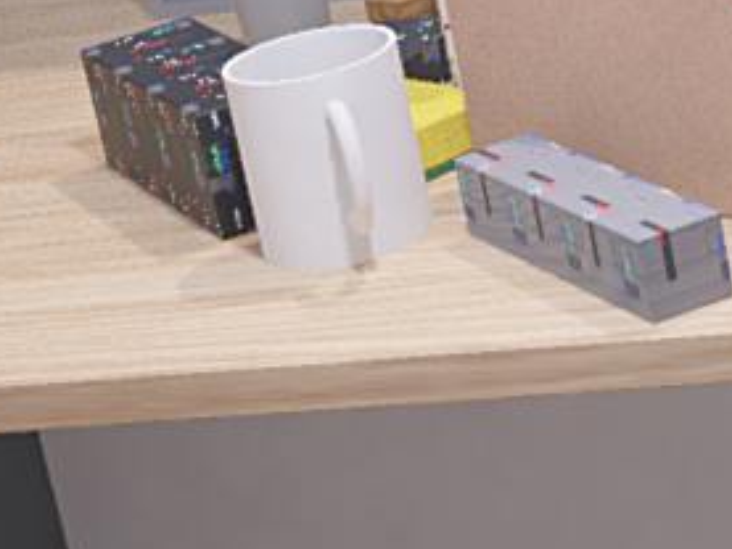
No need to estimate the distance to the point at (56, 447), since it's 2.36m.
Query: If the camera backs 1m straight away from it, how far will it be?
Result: 3.36m
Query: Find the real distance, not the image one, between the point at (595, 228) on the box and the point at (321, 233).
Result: Roughly 0.15m
